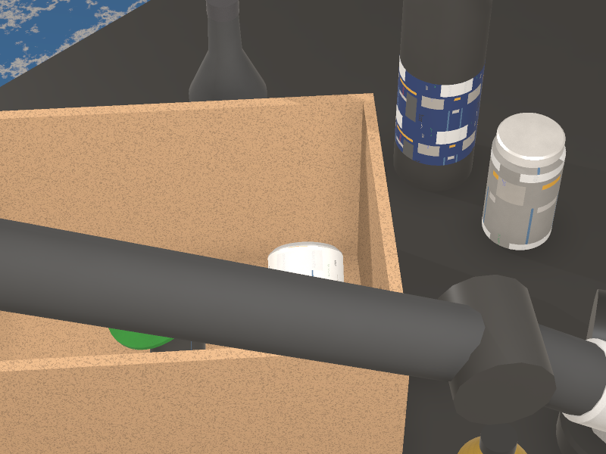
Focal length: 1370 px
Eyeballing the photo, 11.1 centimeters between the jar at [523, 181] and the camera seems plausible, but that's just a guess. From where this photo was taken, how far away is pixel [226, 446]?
Pixel [226, 446] has a depth from the camera of 116.3 centimeters.
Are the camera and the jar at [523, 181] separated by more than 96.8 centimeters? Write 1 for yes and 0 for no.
1
